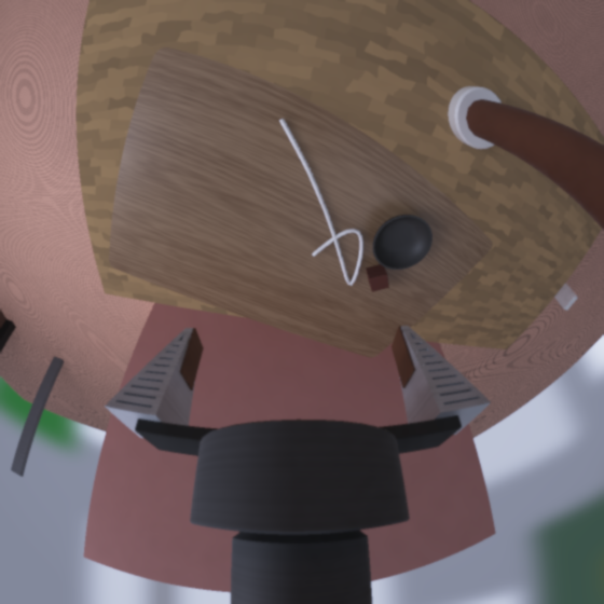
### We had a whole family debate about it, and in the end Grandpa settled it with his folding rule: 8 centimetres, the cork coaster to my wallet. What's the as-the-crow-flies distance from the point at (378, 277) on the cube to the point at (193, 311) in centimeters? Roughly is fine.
63

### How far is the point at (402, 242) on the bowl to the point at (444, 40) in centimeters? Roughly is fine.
31

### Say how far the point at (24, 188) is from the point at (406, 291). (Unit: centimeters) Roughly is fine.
177

